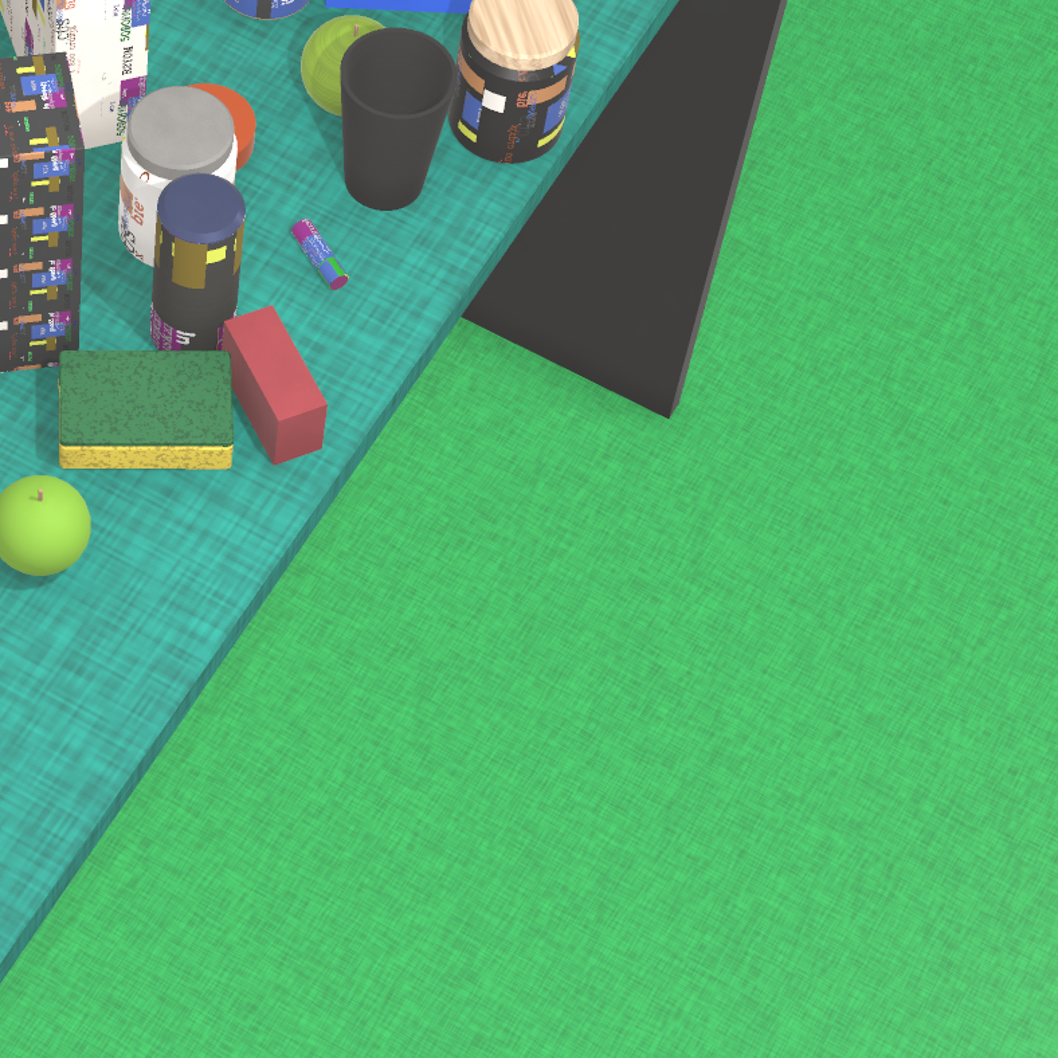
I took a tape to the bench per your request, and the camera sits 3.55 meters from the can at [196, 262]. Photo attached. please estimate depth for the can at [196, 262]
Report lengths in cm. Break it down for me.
Depth = 355.0 cm, as given
No estimate is needed, so the answer is 355.0 cm.
